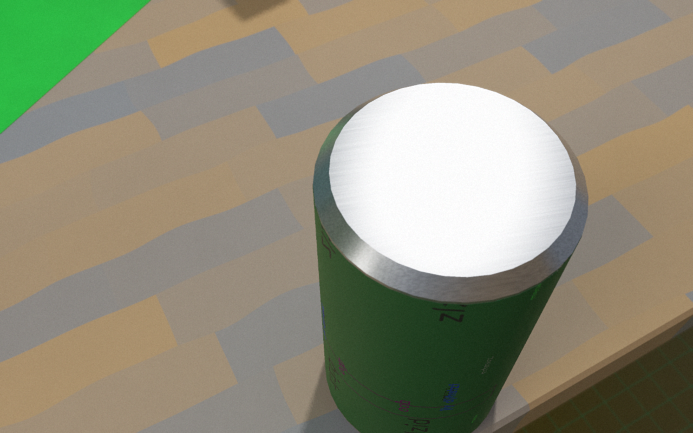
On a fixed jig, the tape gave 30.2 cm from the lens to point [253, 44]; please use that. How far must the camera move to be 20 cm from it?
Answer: It works out to 10.2 cm.
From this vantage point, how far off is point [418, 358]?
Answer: That's 14.1 cm.
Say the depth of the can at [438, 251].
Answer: That's 12.1 cm.
